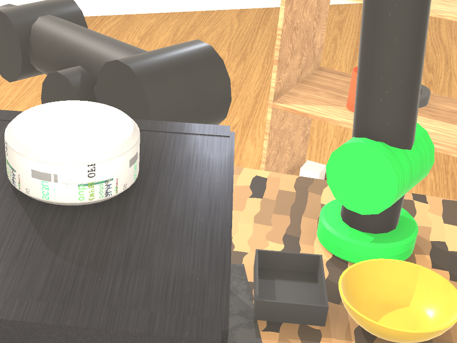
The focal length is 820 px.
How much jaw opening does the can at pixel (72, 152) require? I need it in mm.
about 82 mm
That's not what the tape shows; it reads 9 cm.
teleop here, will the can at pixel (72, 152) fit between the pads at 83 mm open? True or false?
false
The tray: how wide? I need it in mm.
about 93 mm
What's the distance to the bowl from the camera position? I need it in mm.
about 1048 mm
